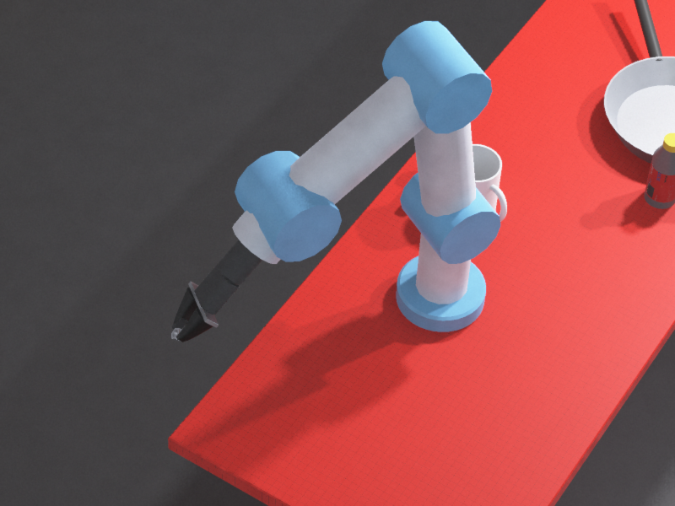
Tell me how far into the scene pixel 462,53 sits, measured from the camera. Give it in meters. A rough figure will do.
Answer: Approximately 2.5 m.
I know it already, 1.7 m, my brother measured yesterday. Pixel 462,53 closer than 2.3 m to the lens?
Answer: Yes.
